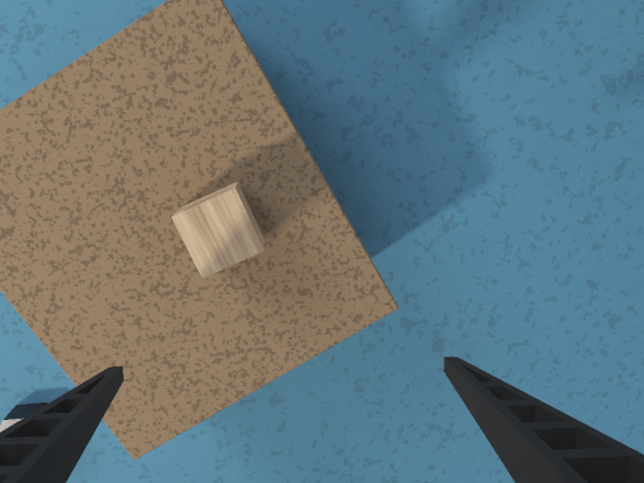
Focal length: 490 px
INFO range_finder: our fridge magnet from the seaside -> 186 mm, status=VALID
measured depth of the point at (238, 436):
310 mm
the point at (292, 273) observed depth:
212 mm
